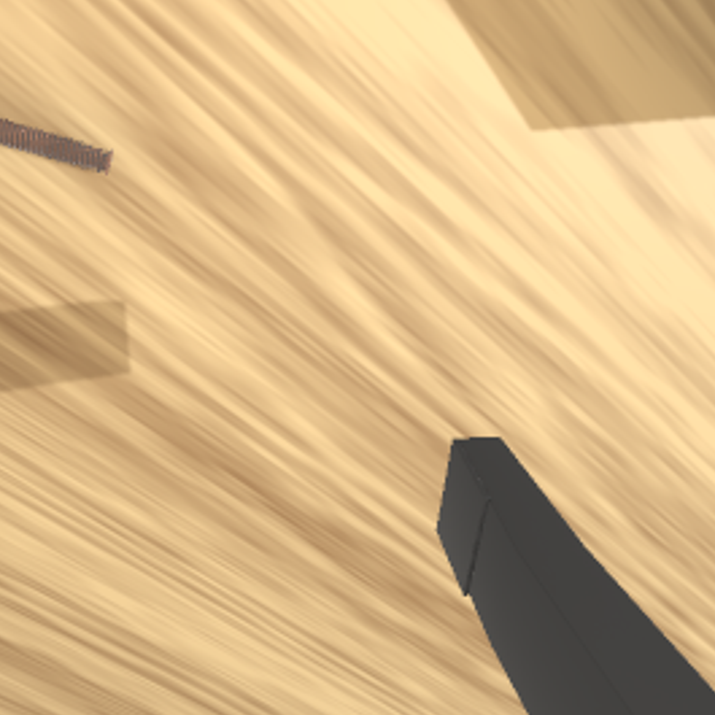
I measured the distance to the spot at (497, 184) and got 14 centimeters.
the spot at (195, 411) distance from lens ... 15.1 centimeters.
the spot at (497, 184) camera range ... 14 centimeters.
